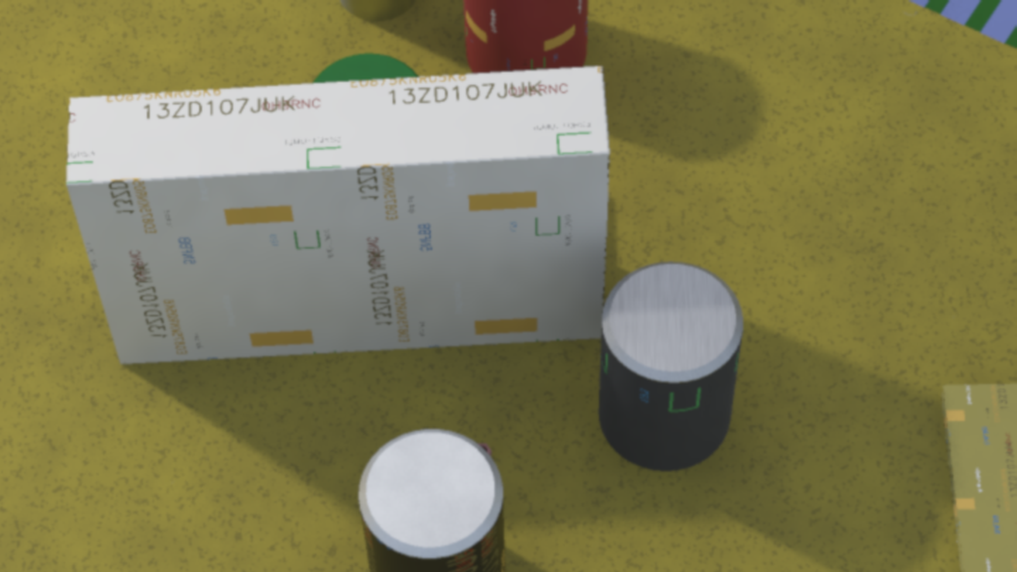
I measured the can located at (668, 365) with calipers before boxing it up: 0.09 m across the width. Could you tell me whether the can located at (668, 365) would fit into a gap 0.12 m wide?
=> Yes.
